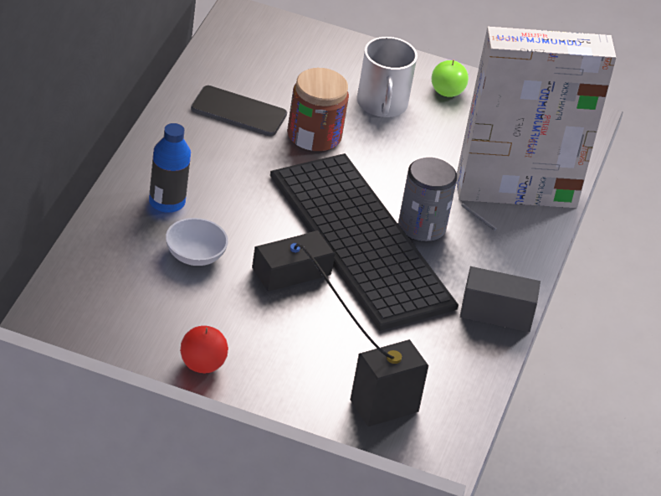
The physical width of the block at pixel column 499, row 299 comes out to 0.1 metres.
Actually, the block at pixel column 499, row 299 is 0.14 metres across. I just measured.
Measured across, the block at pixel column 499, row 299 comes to 0.14 metres.
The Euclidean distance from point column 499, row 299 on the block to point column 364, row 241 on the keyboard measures 0.32 metres.
